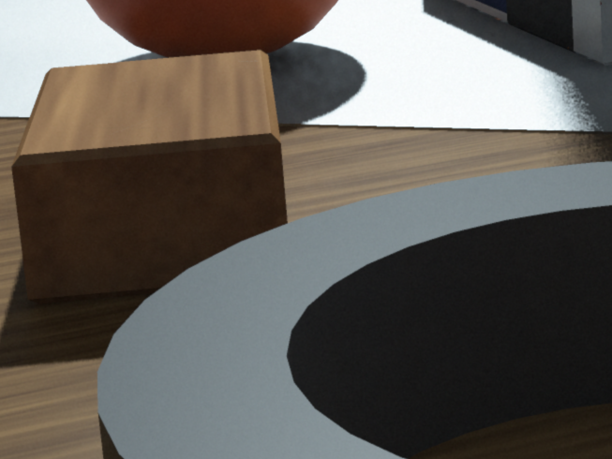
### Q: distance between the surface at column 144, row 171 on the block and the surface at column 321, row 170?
2.6in

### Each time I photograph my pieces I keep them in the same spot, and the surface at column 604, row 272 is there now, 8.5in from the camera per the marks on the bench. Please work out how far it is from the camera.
8.5in

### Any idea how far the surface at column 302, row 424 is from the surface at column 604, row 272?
2.5in

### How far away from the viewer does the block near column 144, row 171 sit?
10.4in

